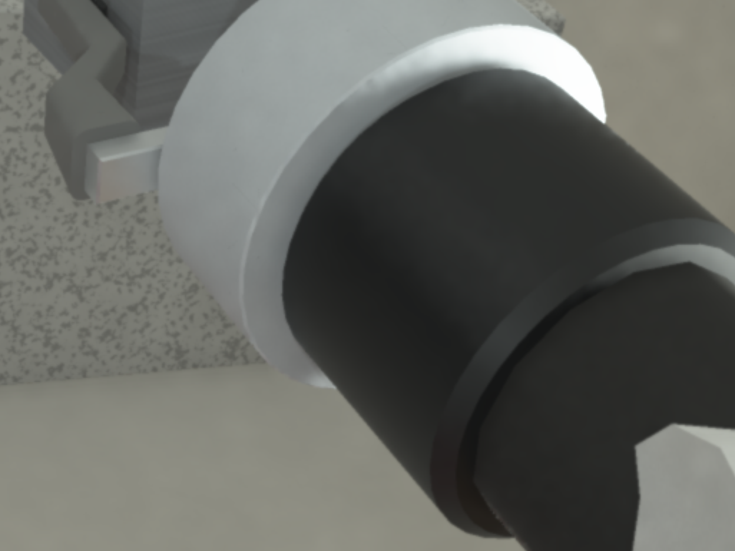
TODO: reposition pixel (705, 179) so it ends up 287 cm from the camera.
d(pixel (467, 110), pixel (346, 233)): 3 cm
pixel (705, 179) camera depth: 281 cm
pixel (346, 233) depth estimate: 30.3 cm
